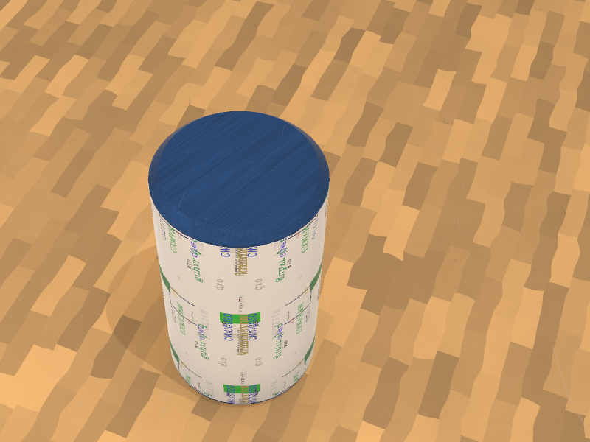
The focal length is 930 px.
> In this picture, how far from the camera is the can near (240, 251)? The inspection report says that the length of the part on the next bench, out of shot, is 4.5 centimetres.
about 32 centimetres
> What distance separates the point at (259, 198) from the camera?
about 32.6 centimetres
